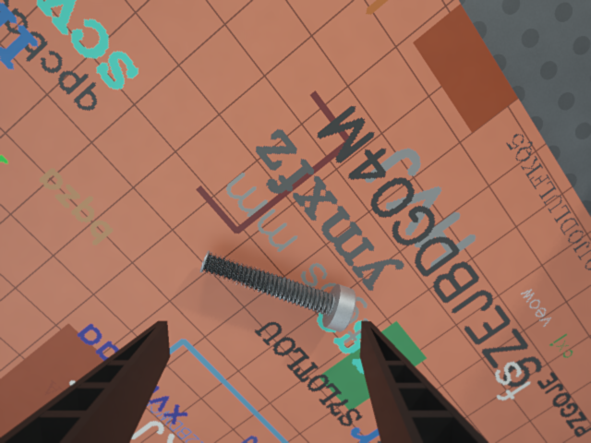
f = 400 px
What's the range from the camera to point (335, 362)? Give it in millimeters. 223 millimetres, roughly.
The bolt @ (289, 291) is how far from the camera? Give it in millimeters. Its depth is about 195 millimetres.
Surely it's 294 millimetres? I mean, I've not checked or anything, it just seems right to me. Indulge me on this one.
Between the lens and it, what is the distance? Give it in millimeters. Estimated at 195 millimetres.
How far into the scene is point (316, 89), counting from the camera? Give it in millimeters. Roughly 186 millimetres.
